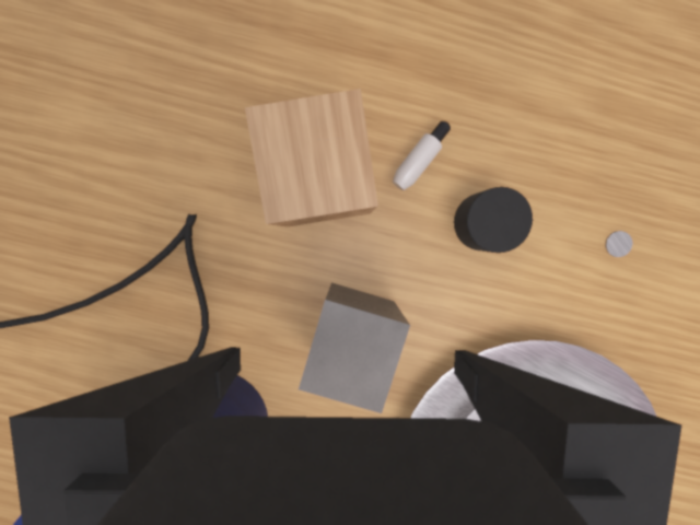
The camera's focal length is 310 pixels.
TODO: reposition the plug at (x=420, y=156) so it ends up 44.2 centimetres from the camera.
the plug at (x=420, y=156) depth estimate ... 19.9 centimetres.
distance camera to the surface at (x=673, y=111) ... 21.1 centimetres.
